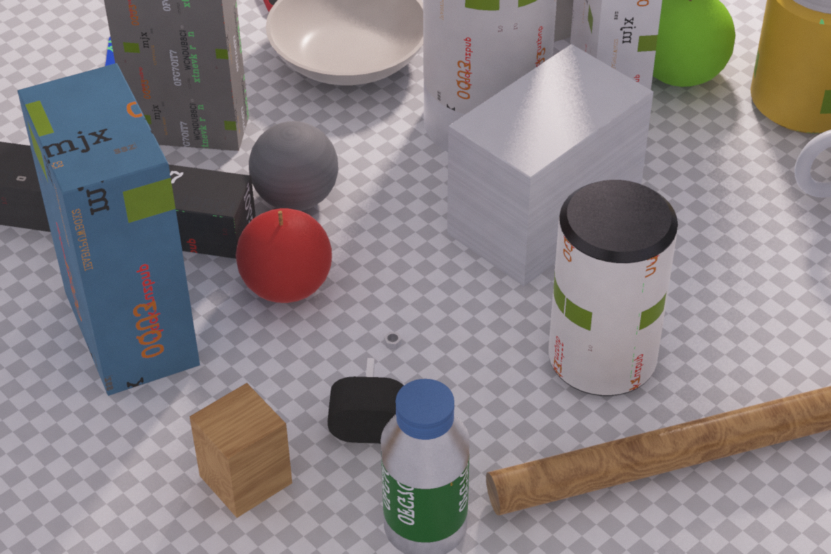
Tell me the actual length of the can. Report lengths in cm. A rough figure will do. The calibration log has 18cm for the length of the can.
It's 18cm long.
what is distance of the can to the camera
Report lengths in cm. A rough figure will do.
122cm from the camera.
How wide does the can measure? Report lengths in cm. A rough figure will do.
9cm
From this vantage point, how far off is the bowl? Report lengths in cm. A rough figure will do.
The depth is 164cm.
